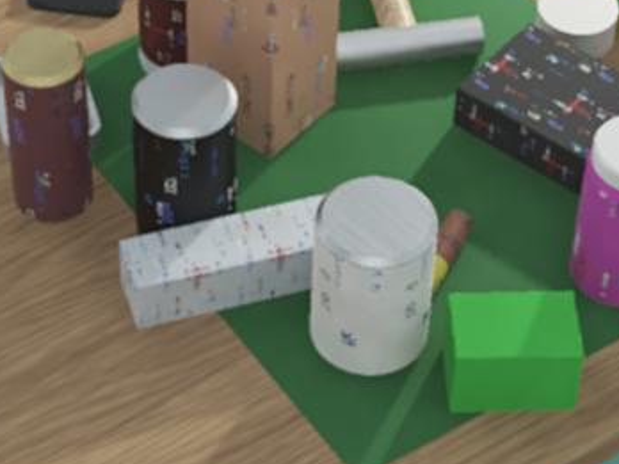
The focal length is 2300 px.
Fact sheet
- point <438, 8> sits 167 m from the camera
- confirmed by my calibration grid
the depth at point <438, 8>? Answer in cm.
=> I think there's been a mix-up: it looks like 167 cm, not 167 m.
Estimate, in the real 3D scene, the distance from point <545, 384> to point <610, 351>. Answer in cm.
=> 7 cm
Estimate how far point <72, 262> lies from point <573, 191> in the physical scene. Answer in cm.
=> 34 cm
